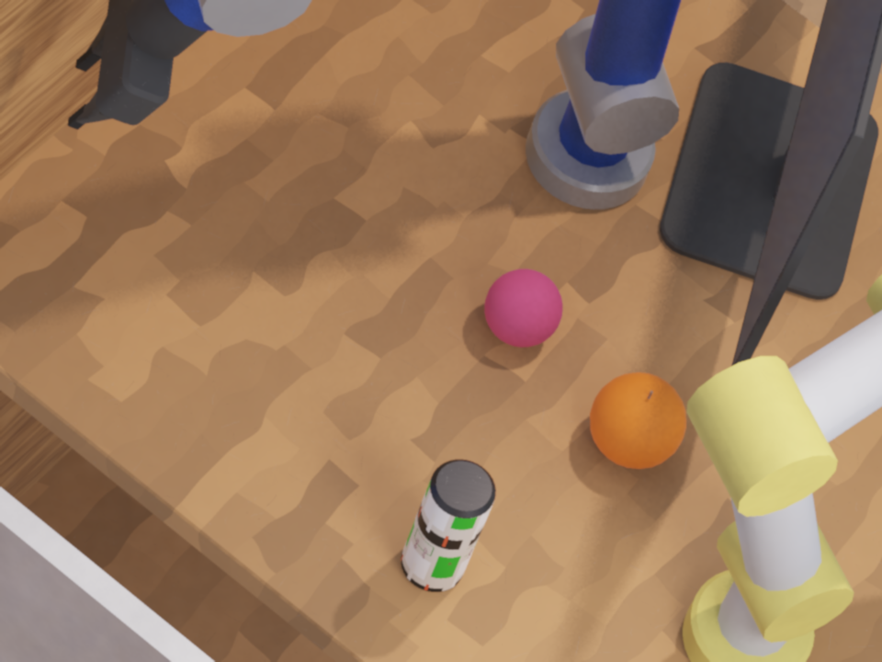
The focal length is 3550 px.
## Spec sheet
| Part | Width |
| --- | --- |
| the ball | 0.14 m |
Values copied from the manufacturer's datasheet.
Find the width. 0.14 m
